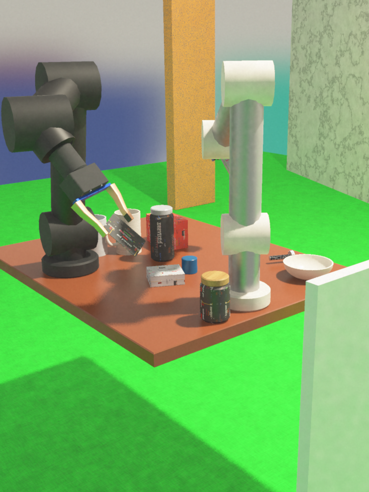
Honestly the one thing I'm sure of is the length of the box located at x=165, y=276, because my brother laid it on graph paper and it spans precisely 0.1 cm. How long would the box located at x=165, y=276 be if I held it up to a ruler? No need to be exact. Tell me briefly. That 0.1 cm doesn't fit this picture. I'd estimate 0.1 meters.
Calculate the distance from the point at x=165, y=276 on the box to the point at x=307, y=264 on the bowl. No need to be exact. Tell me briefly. About 0.4 meters, straight-line.
